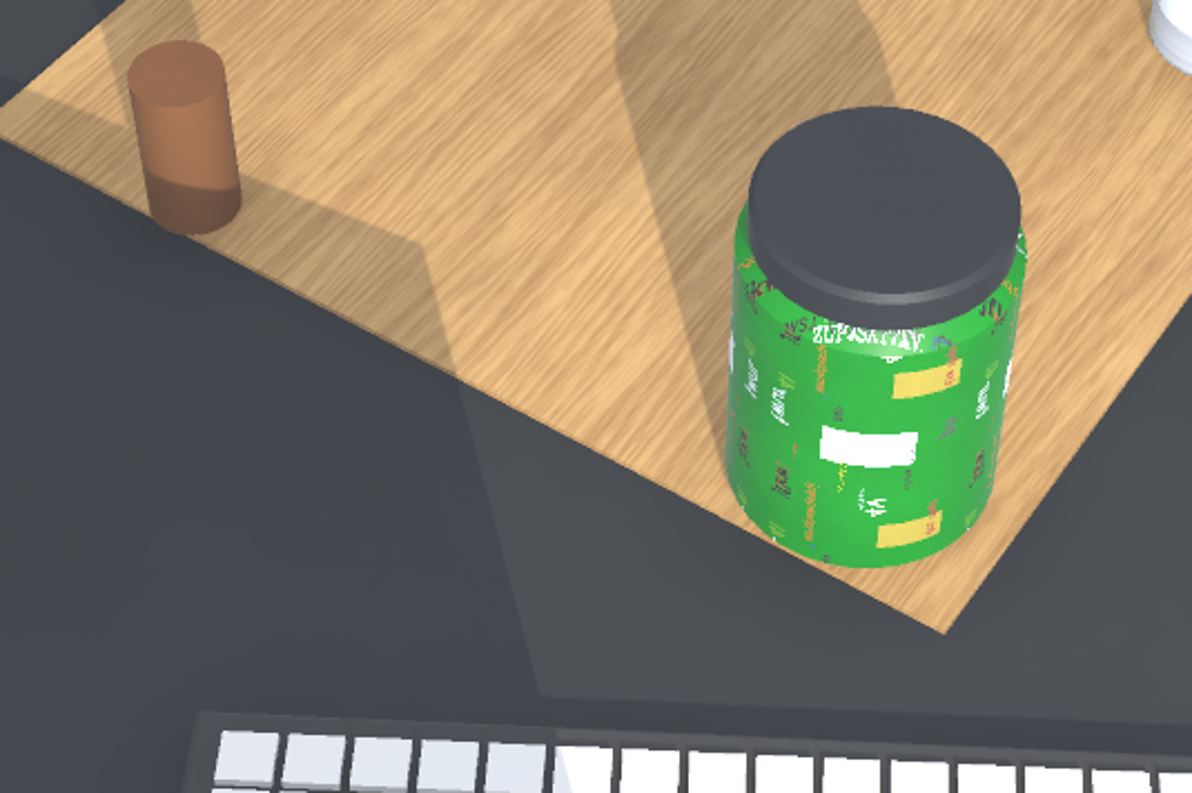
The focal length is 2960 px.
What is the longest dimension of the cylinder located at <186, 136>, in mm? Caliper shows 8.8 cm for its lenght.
The span of the cylinder located at <186, 136> along its longest direction is 88 millimeters.

